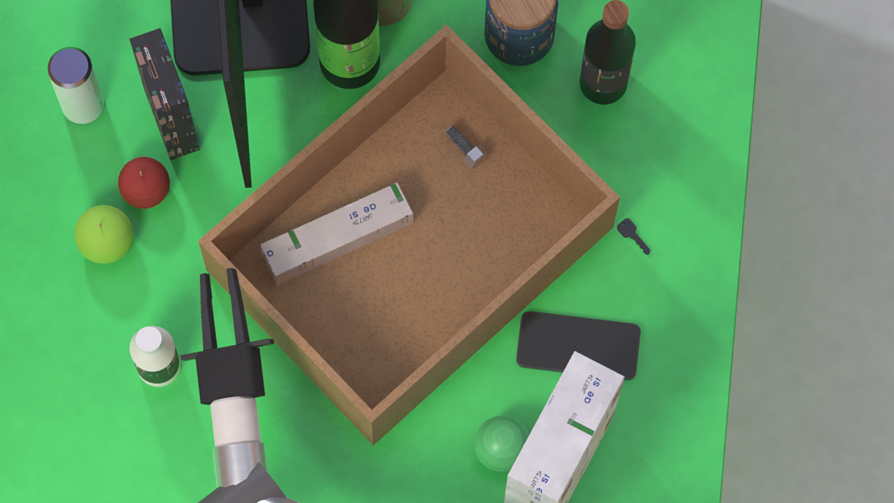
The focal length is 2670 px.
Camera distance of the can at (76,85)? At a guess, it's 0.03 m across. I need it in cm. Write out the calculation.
Physical size ~ 5.1 cm
Edges: (55, 92), (96, 78)
Size in the image = sqrt((96 - 55)**2 + (92 - 78)**2) = 43 px
Depth = focal length * physical size / size in the image = 2670 * 5.1 / 43 = 316.7 cm
